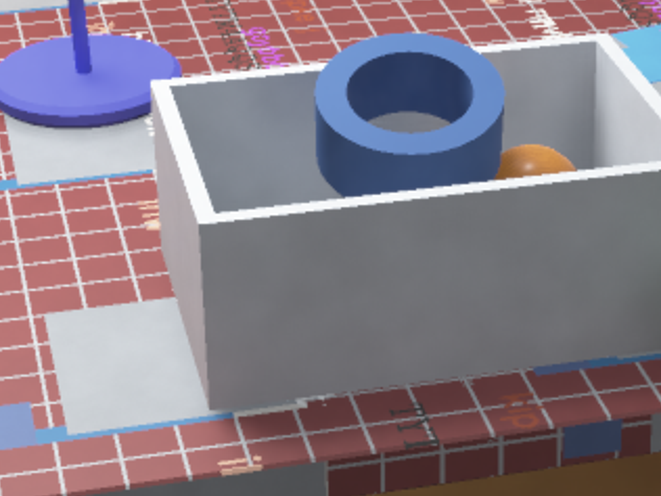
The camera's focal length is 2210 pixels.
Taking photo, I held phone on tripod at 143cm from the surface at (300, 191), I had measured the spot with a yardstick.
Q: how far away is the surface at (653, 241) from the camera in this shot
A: 128cm
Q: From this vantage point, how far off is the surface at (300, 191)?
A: 143cm
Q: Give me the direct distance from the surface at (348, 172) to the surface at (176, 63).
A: 40cm
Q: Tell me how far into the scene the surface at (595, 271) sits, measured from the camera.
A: 128cm
